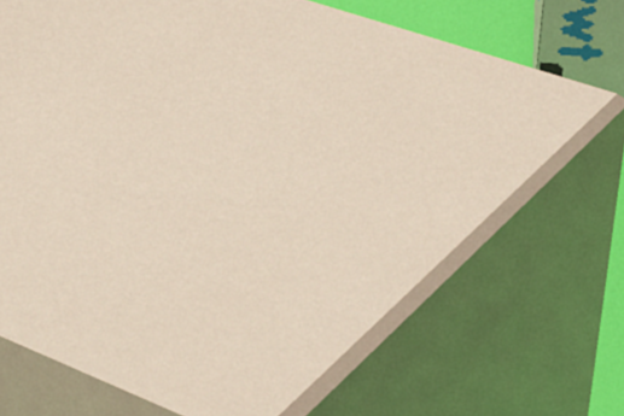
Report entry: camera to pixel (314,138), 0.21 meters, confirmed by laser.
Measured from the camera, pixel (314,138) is 0.21 meters away.
